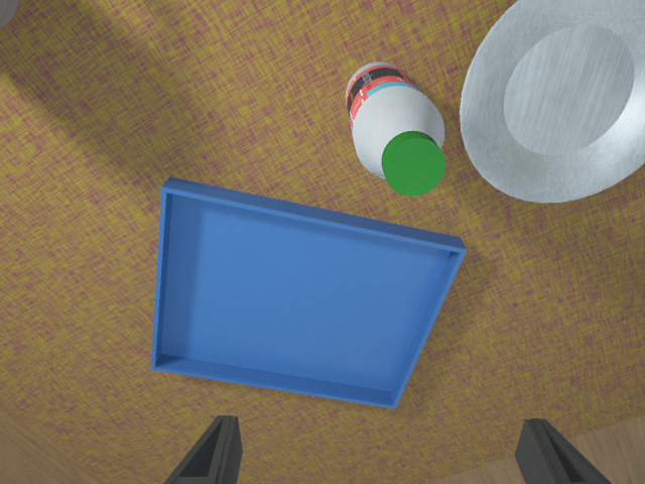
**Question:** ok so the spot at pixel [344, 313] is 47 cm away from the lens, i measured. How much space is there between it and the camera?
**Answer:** 47 cm.

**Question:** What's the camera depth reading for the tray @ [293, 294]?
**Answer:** Approximately 45.9 cm.

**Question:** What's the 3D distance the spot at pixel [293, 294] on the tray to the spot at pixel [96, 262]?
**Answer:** Approximately 19.7 cm.

